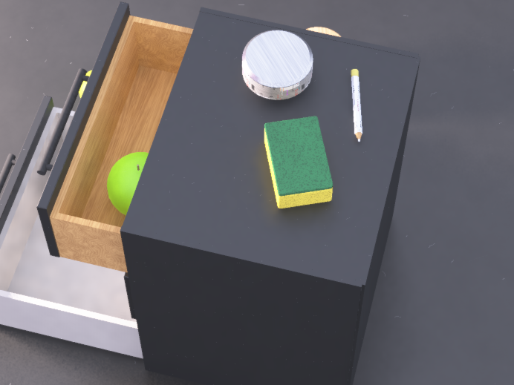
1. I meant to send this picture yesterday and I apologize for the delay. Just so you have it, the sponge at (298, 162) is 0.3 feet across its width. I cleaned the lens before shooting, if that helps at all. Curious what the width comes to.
0.3 feet
